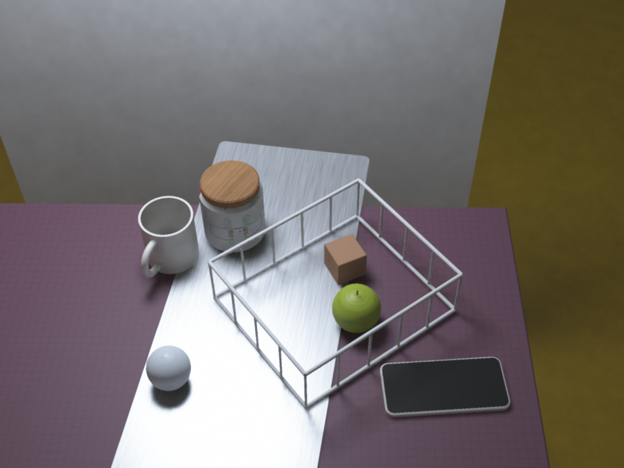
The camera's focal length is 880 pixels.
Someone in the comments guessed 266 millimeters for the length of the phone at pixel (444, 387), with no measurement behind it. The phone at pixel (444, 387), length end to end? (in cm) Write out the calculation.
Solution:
Depth ~ 111.2 cm
Endpoints: (382, 390), (505, 383)
Apparent span = sqrt((505 - 382)**2 + (390 - 383)**2) = 123 px
Physical span = depth * apparent span / focal length = 111.2 * 123 / 880 = 15.5 cm
